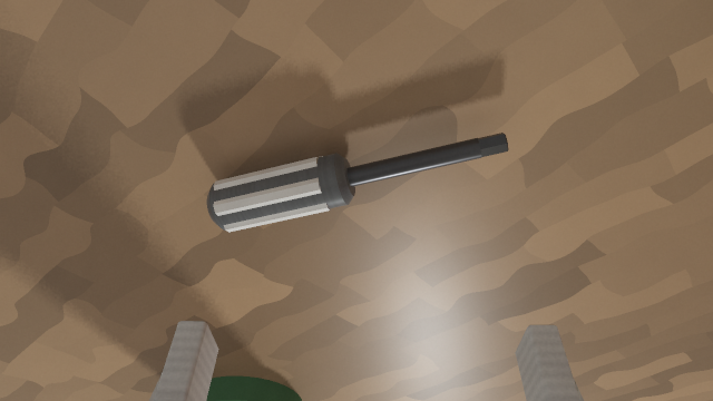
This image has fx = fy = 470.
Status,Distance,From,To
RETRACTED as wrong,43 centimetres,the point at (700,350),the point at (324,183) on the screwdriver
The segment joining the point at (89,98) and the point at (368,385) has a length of 26.8 centimetres.
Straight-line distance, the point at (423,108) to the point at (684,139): 10.8 centimetres.
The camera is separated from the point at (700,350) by 31.1 centimetres.
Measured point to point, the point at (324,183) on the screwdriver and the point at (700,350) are 29.4 centimetres apart.
